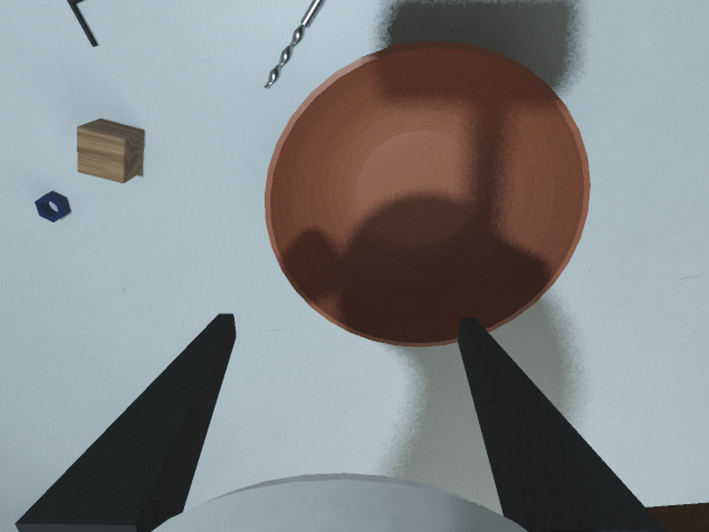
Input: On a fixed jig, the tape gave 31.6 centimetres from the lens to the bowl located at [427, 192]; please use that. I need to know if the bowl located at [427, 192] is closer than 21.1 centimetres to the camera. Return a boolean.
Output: False
